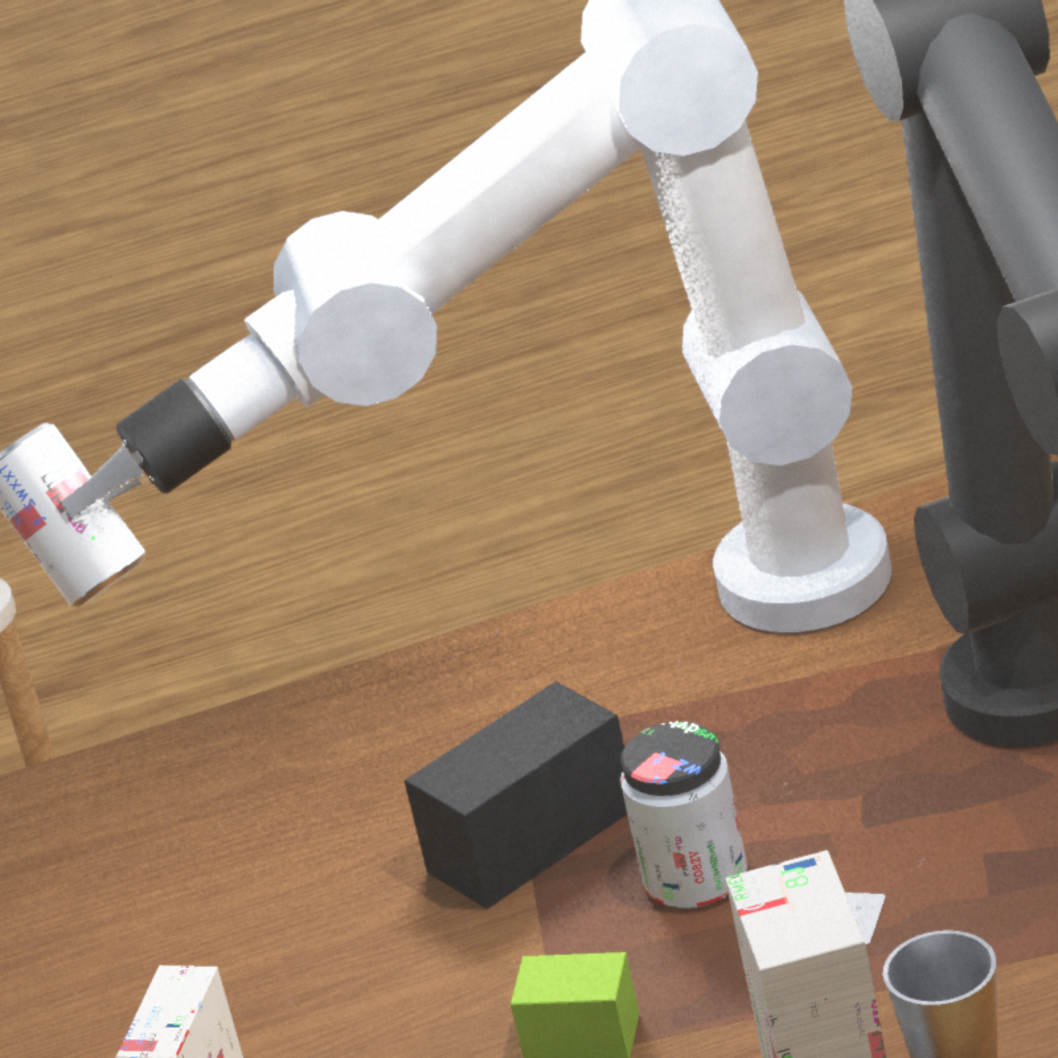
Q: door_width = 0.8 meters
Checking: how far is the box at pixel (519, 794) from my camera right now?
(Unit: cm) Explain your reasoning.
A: Actual size ≈ 10.8 cm
Edge pixels: (480, 731), (564, 856)
Size in pixels = √((564 − 480)² + (856 − 731)²) = 151 px
Focal length ≈ 4700 px
Depth = focal length × actual size / size in pixels = 4700 × 10.8 / 151 = 336.2 cm
